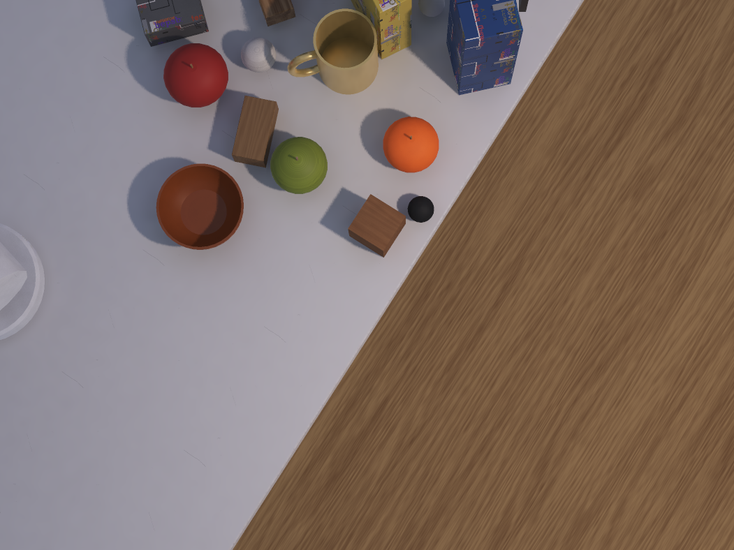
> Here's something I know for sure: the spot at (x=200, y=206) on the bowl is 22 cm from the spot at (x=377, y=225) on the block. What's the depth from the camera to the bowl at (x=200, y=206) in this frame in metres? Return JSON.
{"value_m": 1.99}
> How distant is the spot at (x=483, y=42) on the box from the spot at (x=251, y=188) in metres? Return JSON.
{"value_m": 0.36}
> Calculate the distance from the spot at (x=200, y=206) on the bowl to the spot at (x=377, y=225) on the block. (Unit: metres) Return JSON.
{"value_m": 0.22}
